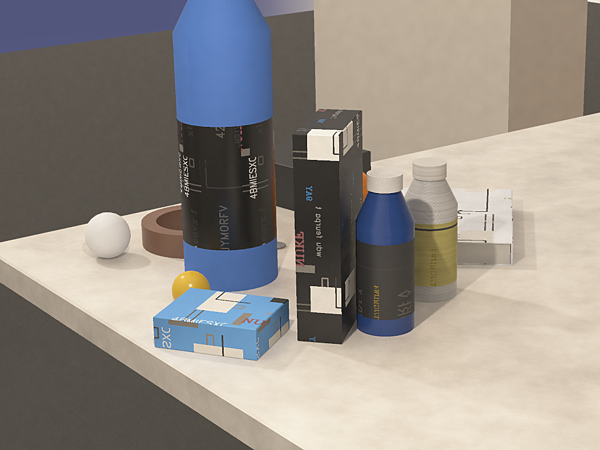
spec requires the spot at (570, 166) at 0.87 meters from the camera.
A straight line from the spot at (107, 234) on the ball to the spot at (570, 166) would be 0.6 meters long.
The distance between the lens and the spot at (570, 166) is 1.65 meters.
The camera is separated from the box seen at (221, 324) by 1.12 meters.
